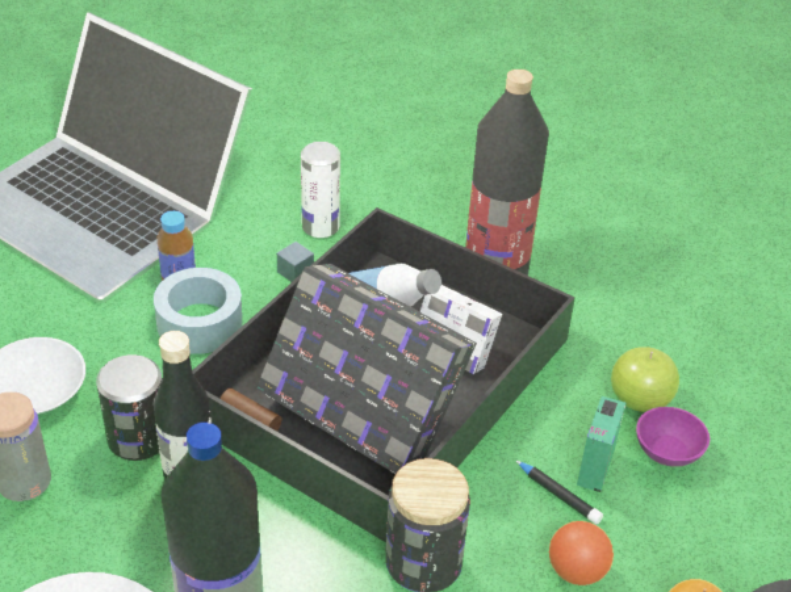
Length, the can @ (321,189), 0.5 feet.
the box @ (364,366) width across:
0.8 feet
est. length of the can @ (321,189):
0.5 feet
